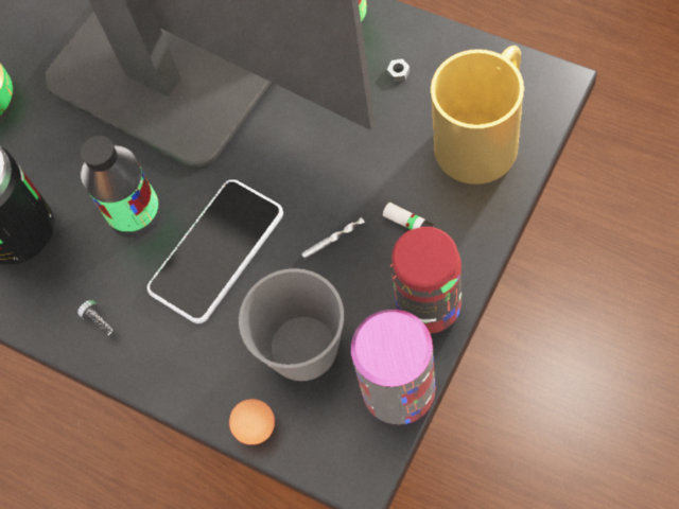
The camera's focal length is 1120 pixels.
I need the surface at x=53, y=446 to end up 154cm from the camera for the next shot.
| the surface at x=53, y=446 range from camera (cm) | 189 |
